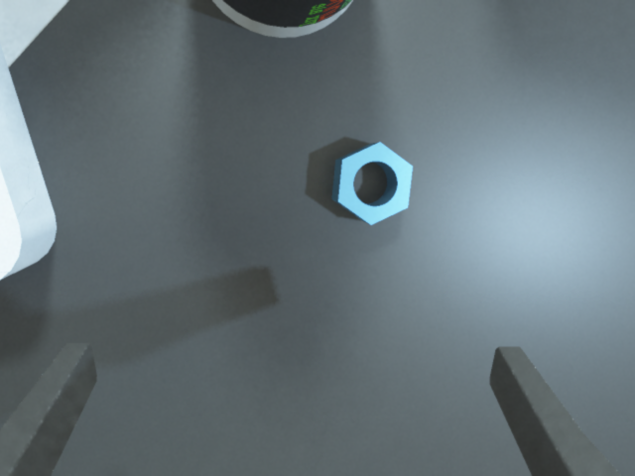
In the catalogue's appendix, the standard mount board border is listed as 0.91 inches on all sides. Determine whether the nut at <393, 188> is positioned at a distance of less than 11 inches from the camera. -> yes
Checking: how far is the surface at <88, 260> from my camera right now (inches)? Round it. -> roughly 8 inches
